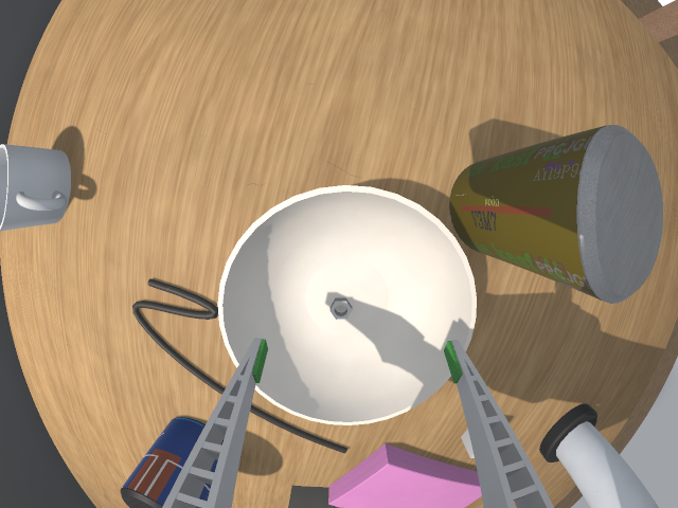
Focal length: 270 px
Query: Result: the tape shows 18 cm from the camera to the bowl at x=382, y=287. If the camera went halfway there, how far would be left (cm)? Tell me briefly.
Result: It works out to 9 centimetres.
